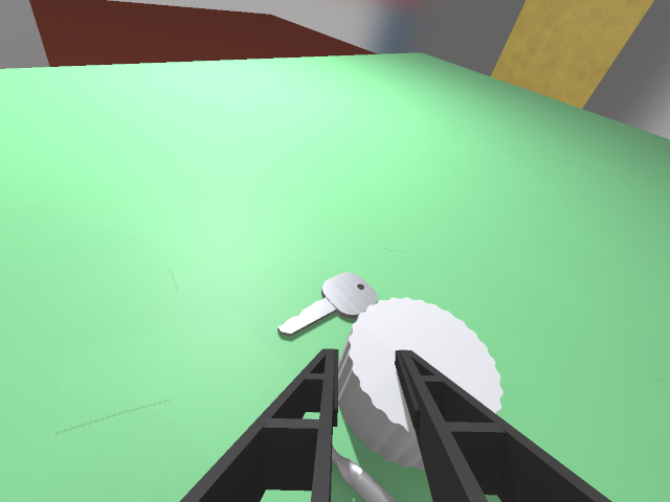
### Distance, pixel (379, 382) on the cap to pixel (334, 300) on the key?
Roughly 0.058 m

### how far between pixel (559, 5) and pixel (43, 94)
Roughly 2.249 m

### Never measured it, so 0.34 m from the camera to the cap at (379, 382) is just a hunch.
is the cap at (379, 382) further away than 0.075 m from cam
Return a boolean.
True

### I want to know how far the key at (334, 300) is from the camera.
Roughly 0.165 m

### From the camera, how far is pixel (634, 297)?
Roughly 0.226 m

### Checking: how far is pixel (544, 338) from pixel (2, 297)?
Roughly 0.252 m

